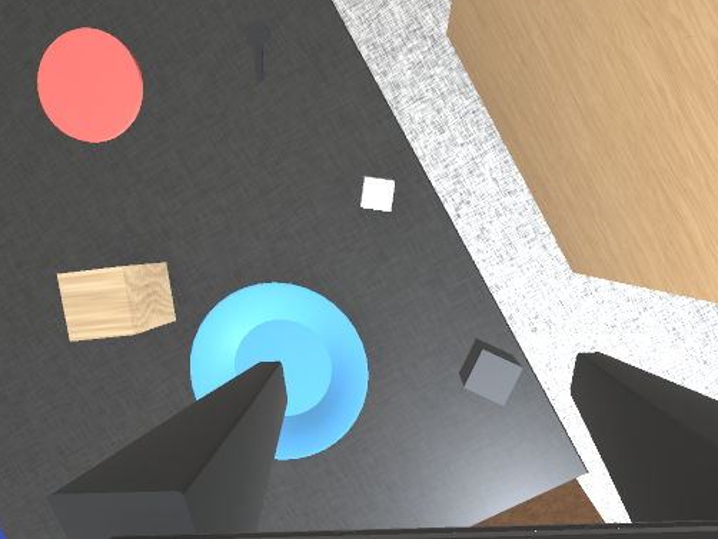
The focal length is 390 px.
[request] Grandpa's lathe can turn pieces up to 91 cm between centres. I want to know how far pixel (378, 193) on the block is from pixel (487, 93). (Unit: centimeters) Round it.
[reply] 79
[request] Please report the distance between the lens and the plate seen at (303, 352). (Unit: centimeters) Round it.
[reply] 39
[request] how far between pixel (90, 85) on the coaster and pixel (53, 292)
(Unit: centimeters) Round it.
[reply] 21
